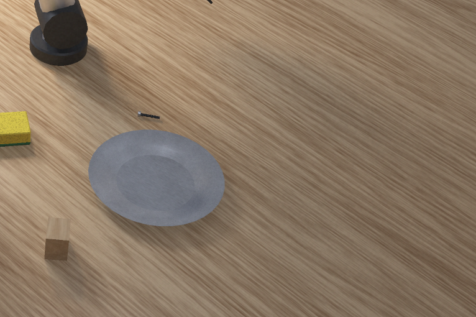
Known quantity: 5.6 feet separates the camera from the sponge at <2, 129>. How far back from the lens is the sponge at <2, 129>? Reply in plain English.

I'll go with the given 5.6 feet.

